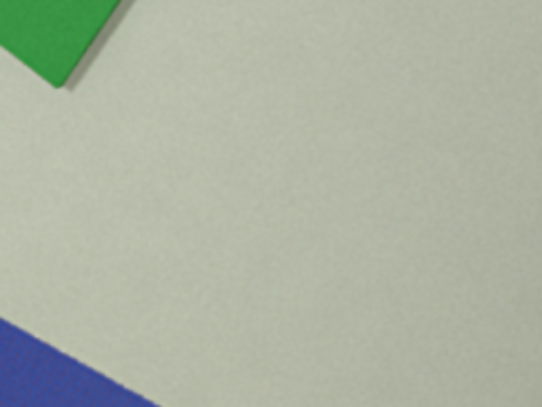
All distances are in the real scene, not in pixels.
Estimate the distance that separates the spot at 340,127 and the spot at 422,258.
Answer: 7.4 cm
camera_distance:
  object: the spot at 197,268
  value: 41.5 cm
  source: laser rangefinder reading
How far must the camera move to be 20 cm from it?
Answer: 21.5 cm
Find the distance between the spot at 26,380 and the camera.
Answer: 128.4 cm
